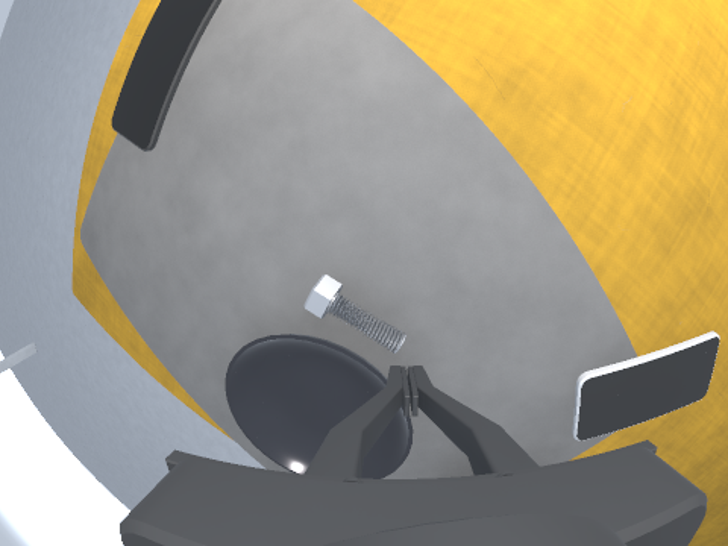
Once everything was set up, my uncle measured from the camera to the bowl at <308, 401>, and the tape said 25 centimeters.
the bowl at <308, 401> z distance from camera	25 centimeters.
